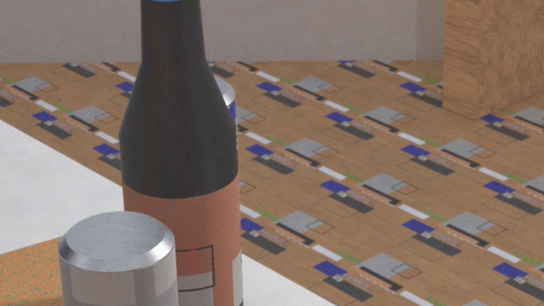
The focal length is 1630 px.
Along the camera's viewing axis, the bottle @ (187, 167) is 80.3 cm out.
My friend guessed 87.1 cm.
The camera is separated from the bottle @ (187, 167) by 80.3 cm.
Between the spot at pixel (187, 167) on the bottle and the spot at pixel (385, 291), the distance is 196.2 cm.
